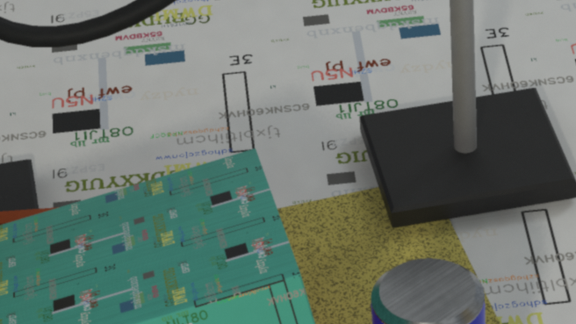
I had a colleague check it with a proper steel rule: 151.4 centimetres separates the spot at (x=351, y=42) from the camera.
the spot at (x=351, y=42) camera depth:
151.4 centimetres
